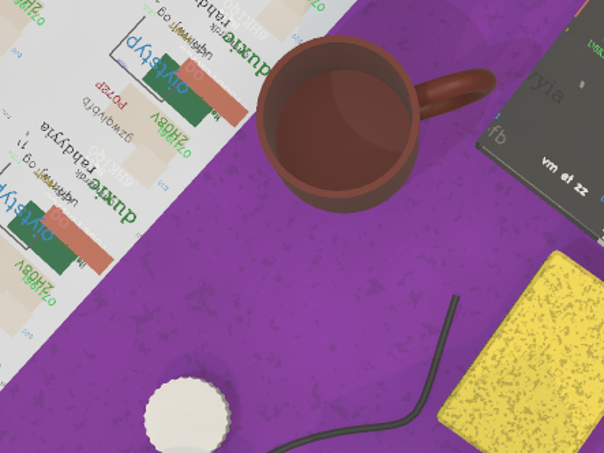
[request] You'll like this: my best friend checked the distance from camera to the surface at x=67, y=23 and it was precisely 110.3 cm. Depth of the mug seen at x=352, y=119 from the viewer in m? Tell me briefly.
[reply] The camera is 1.091 metres from the mug seen at x=352, y=119.
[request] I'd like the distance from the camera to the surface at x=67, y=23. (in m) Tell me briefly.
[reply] Depth: 1.103 metres.
